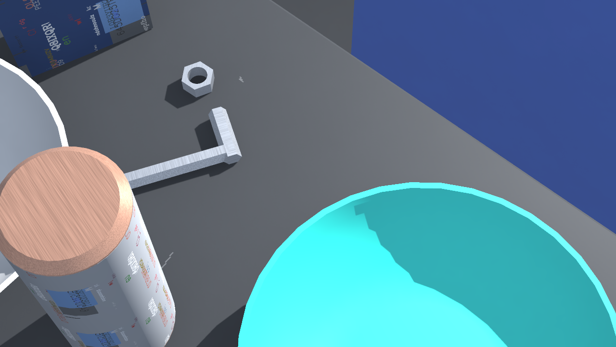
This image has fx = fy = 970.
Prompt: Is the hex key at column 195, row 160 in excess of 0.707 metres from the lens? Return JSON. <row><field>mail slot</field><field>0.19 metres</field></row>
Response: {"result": false}

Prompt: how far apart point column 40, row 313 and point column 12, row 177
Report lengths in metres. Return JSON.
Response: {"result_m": 0.136}

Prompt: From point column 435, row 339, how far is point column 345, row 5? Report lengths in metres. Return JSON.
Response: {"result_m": 1.23}

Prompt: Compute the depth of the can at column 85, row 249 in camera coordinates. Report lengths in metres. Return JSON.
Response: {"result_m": 0.349}

